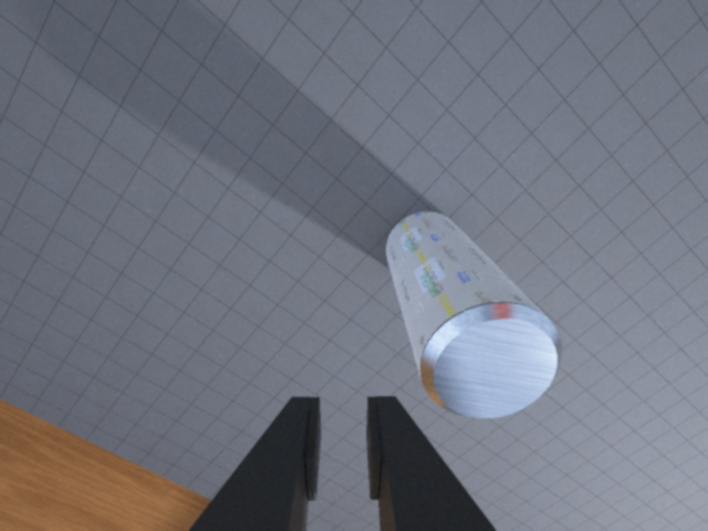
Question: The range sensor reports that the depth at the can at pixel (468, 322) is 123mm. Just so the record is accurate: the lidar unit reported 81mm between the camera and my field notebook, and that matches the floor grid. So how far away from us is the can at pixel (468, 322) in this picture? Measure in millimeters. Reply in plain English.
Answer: The can at pixel (468, 322) has a depth from the camera of 123mm.

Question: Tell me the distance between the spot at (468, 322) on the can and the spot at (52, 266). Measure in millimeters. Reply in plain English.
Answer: The 3D distance between the spot at (468, 322) on the can and the spot at (52, 266) comes to 288mm.

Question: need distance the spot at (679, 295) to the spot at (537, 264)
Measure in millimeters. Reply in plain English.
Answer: The Euclidean distance from the spot at (679, 295) to the spot at (537, 264) measures 119mm.

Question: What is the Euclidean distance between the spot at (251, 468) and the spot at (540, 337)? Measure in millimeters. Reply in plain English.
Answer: In the real scene, the spot at (251, 468) and the spot at (540, 337) are separated by 103mm, point to point.

